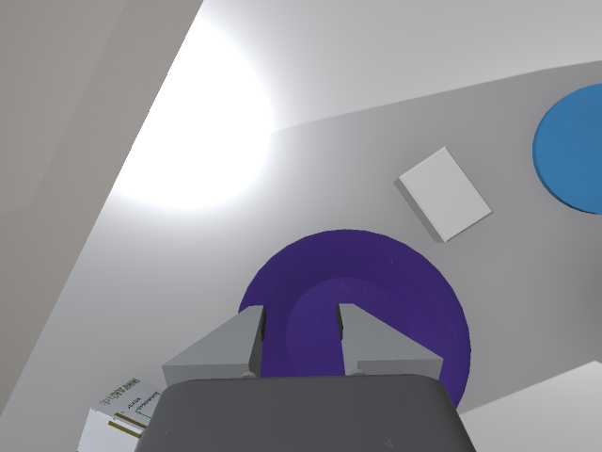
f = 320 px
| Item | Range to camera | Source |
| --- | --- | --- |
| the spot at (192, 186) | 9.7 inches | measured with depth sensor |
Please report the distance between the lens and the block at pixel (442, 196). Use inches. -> 7.8 inches
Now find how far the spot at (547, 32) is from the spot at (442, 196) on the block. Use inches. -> 5.4 inches
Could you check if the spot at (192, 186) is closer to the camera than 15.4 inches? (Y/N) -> Y
